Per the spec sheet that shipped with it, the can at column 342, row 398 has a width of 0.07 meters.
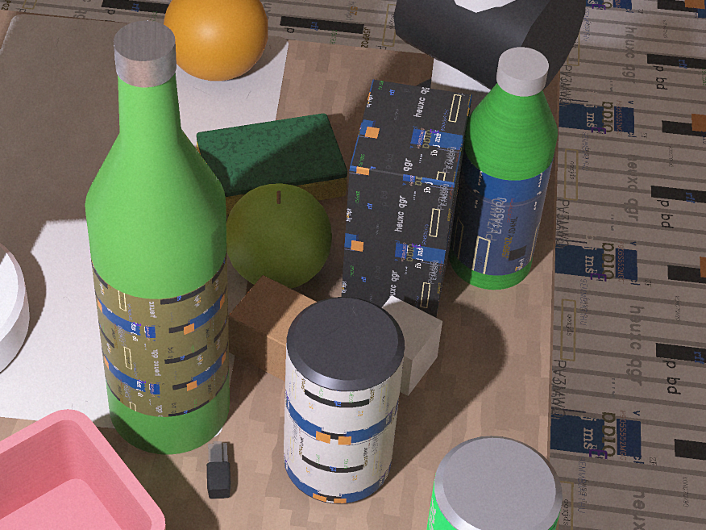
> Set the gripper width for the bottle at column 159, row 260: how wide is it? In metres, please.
0.08 meters
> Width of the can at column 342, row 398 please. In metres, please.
0.07 meters
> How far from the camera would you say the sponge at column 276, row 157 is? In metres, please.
1.19 meters
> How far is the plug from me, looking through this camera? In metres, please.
1.01 meters
